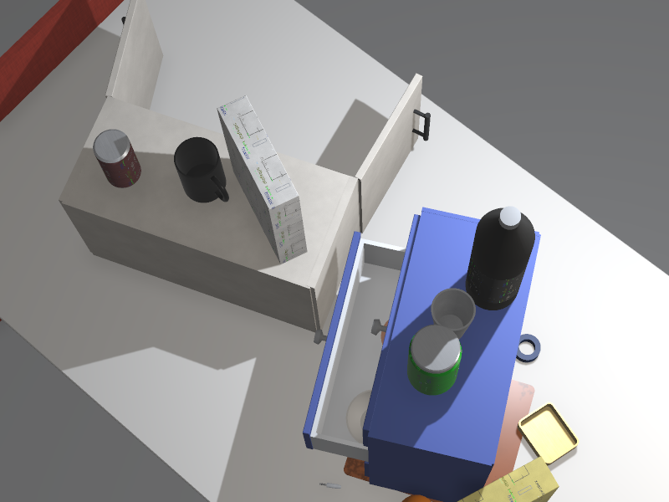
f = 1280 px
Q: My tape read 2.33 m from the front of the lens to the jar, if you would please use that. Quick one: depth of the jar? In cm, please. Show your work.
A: Distance from the camera ~ 233.0 cm (as stated)
So the depth is 233.0 cm.
